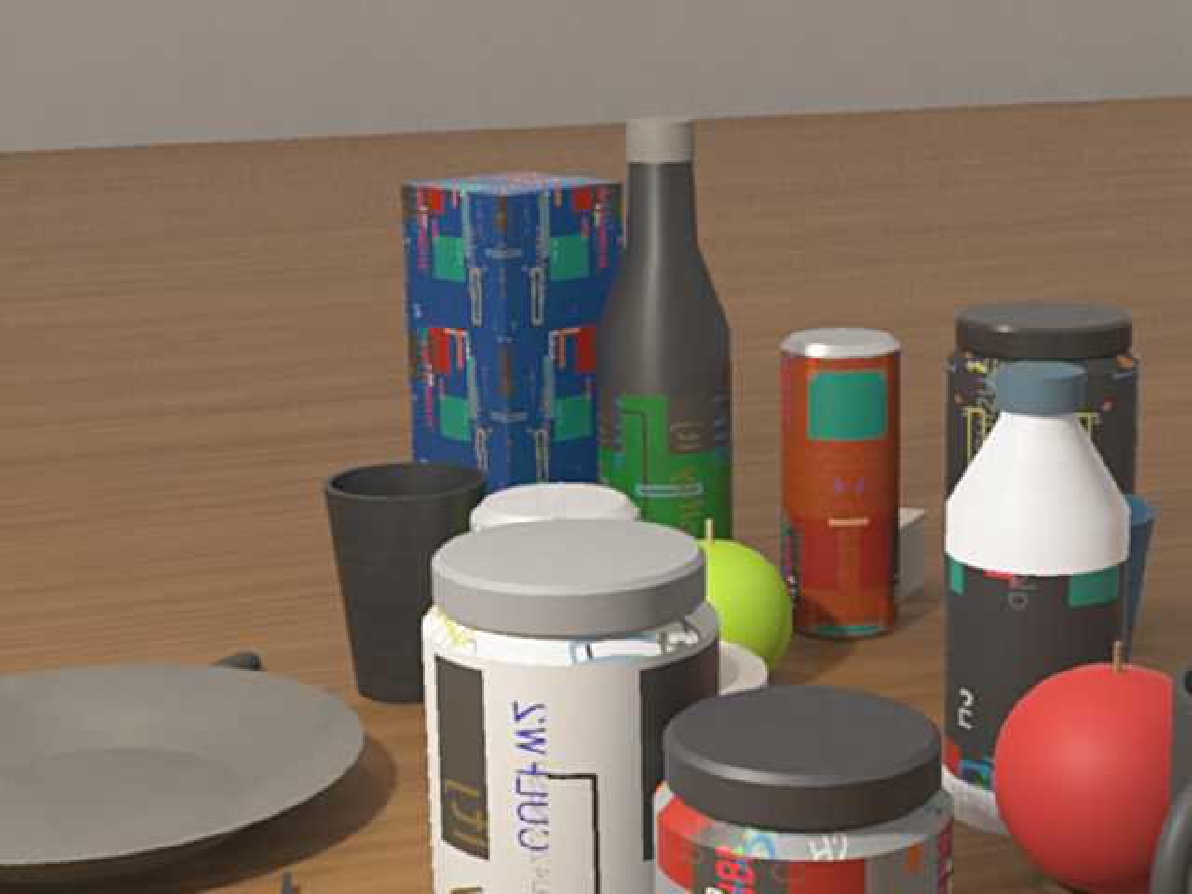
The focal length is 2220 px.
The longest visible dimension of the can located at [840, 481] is 5 inches.
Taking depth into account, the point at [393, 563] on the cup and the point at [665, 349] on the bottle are 6 inches apart.
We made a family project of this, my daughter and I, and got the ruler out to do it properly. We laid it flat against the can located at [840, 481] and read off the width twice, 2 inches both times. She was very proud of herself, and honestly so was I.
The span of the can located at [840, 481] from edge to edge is 2 inches.
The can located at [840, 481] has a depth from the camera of 38 inches.
